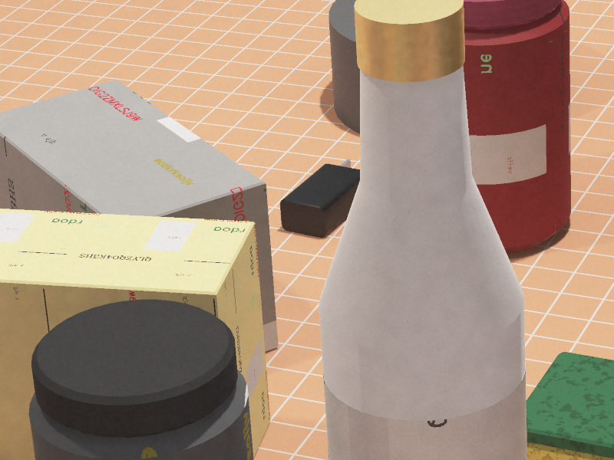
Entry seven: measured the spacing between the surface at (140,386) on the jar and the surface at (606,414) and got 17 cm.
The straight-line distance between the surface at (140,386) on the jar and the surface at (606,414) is 17 cm.
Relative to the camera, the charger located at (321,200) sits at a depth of 87.5 cm.
